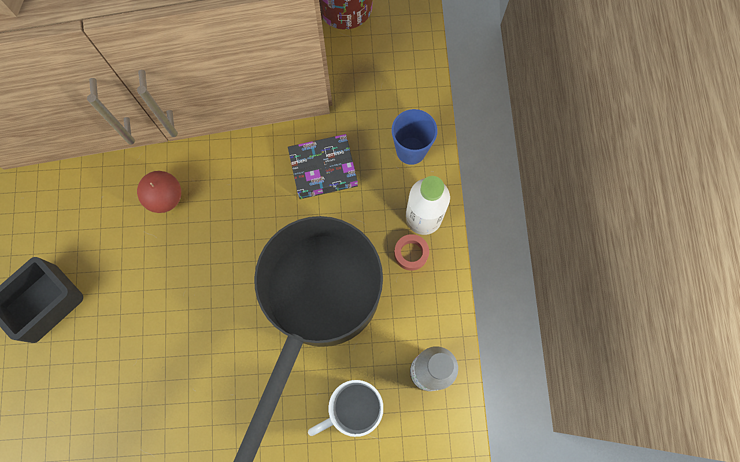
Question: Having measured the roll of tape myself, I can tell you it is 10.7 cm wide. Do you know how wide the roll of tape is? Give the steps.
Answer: Physical span: about 10.7 cm (as stated)
So the width is 10.7 cm.
